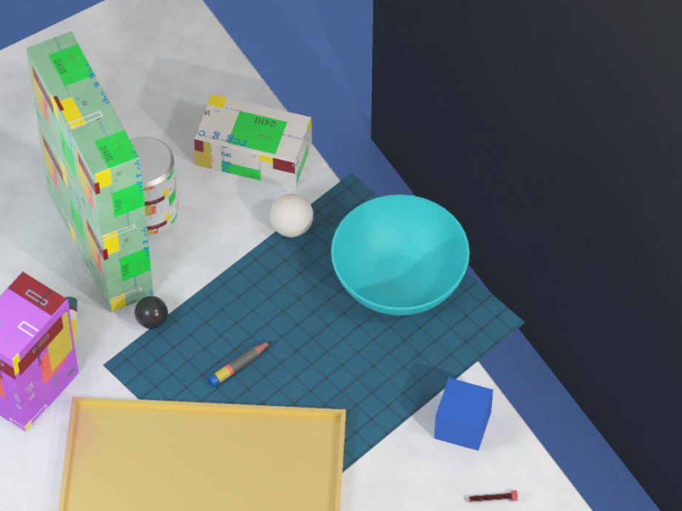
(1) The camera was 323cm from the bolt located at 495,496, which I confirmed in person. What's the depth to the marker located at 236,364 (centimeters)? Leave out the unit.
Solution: 332
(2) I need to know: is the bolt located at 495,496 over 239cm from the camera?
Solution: Yes
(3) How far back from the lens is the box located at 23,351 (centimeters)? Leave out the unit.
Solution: 316
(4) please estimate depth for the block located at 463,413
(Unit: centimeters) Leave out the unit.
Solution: 324
